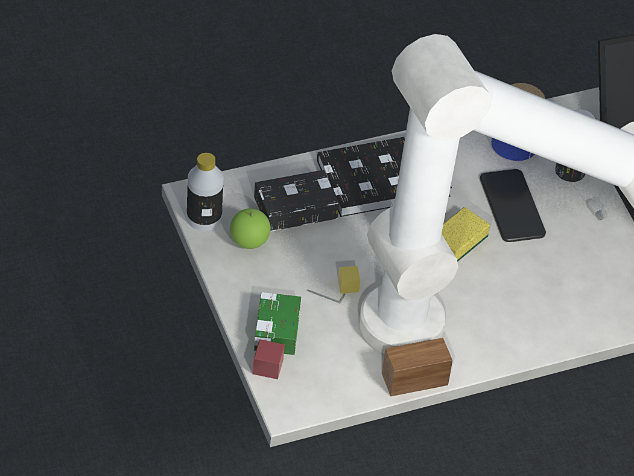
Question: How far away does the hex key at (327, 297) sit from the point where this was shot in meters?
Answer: around 3.44m

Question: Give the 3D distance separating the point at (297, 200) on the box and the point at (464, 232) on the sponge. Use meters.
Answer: around 0.29m

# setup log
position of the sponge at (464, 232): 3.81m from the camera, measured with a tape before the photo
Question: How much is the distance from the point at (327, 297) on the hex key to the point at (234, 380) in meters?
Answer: around 1.09m

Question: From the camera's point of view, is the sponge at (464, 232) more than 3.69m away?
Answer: yes

